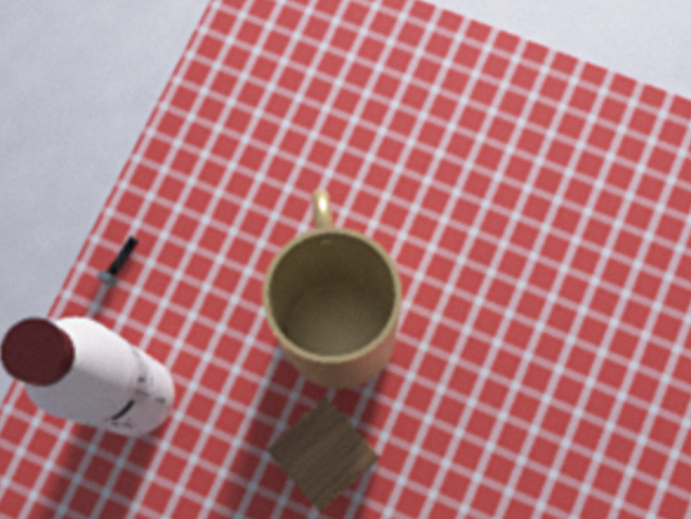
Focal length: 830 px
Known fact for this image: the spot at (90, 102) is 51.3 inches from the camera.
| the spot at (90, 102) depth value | 51.3 inches |
